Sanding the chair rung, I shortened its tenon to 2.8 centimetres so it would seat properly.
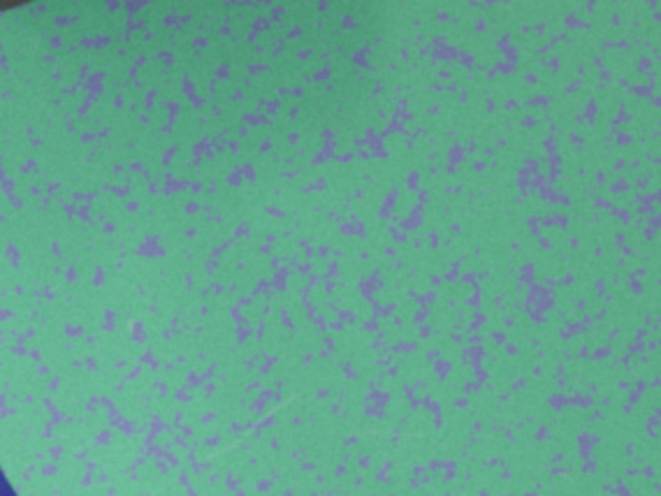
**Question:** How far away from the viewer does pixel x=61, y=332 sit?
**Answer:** 50.9 centimetres

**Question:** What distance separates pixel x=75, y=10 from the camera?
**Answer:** 52.5 centimetres

